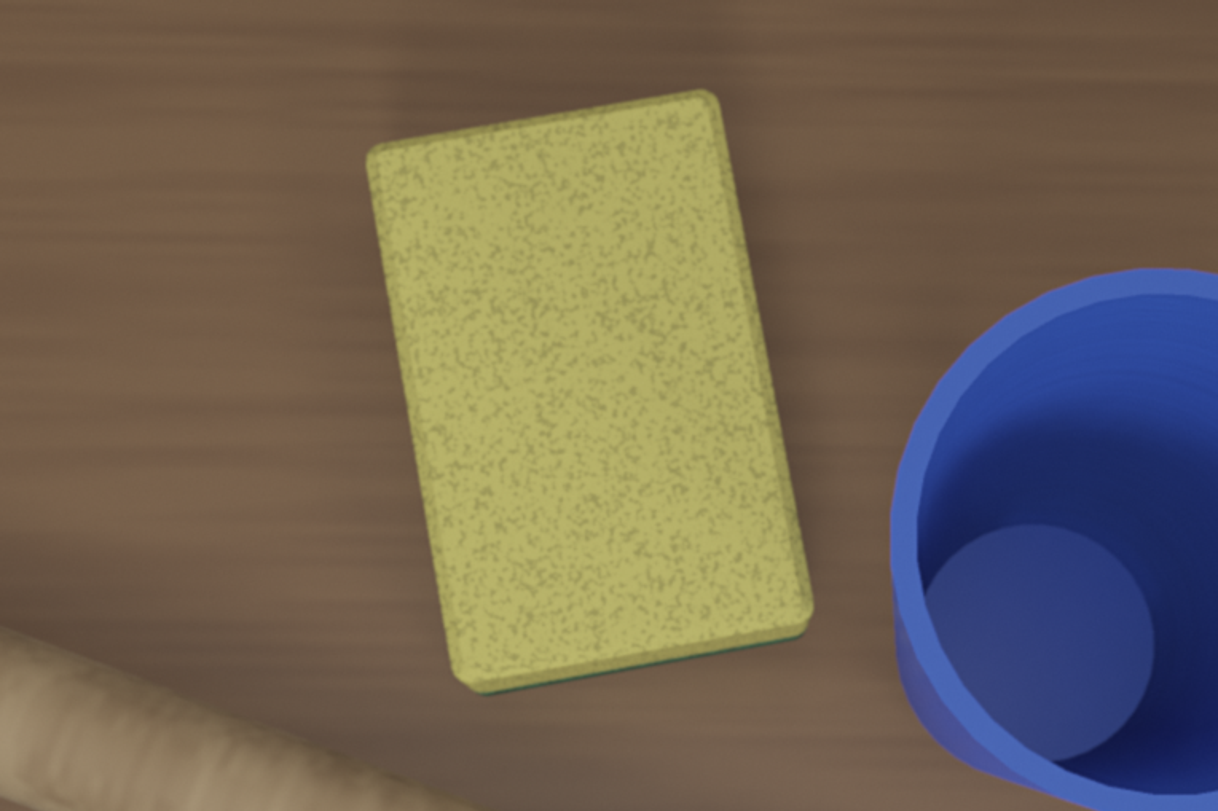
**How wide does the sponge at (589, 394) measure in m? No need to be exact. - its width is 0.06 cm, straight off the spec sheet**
I think there's been a mix-up: it looks like 0.06 m, not 0.06 cm.

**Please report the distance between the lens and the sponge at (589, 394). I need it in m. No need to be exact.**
0.34 m

